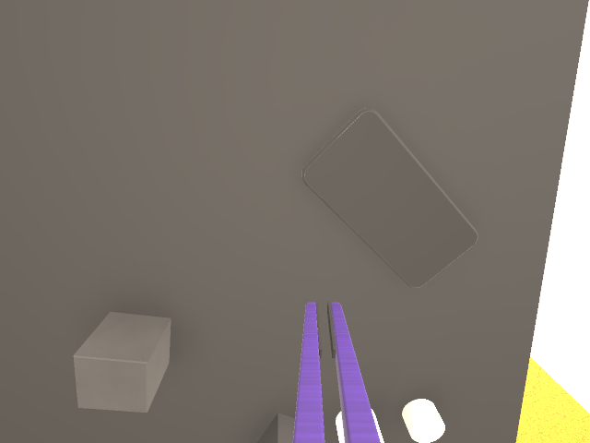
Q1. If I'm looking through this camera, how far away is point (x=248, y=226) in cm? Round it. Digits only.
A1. 23

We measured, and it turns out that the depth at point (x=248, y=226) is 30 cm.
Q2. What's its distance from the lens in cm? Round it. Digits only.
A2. 30

